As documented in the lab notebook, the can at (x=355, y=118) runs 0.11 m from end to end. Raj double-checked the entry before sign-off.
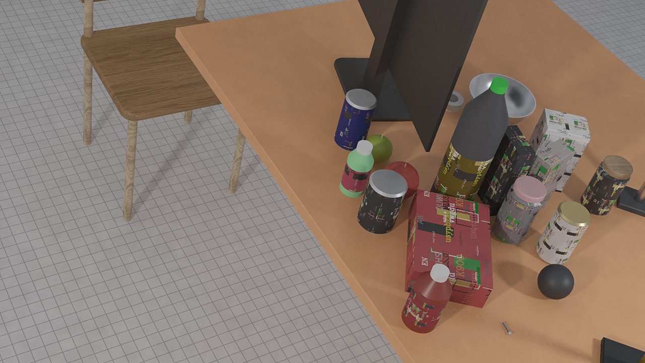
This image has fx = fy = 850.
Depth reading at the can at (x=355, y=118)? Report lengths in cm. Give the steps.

Real size ≈ 11.0 cm (given)
Edges: (345, 150), (364, 89)
Apparent size = √((364 − 345)² + (150 − 89)²) = 64 px
Distance = focal length × real size / apparent size = 850 × 11.0 / 64 = 146.1 cm
